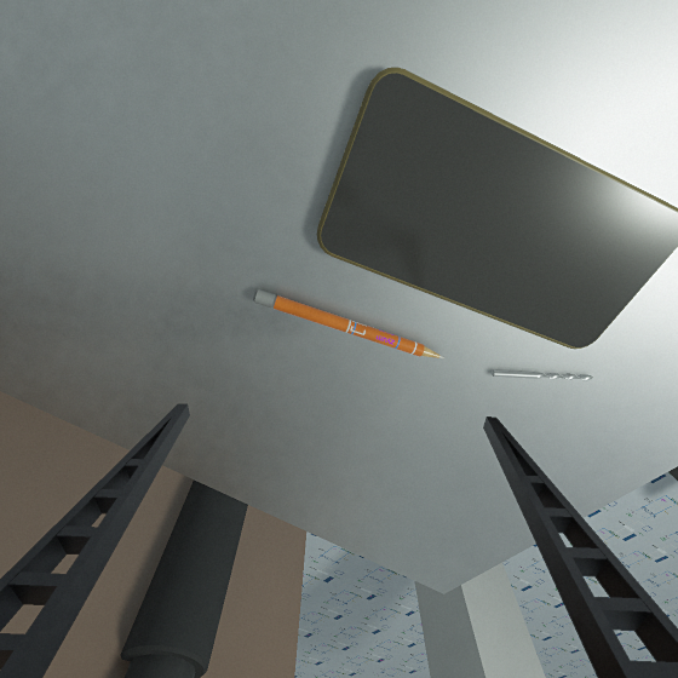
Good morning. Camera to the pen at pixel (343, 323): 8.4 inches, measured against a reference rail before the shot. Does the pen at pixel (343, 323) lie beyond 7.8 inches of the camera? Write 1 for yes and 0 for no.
1
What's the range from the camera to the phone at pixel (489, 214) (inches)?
~7.1 inches
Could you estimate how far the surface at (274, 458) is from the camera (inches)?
~11.1 inches
